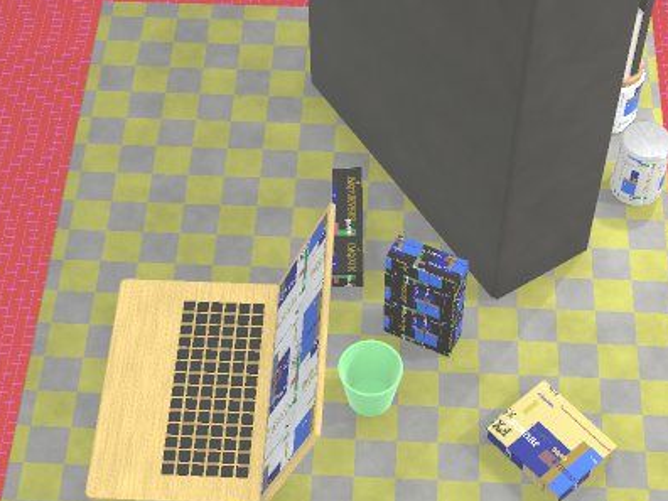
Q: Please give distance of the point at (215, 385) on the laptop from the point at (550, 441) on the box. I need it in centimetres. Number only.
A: 44
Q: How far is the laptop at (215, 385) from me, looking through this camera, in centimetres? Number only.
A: 196
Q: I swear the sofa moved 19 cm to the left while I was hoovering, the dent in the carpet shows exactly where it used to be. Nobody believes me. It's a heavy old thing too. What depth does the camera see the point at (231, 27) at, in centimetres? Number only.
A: 235
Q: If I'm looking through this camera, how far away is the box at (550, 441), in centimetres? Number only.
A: 189
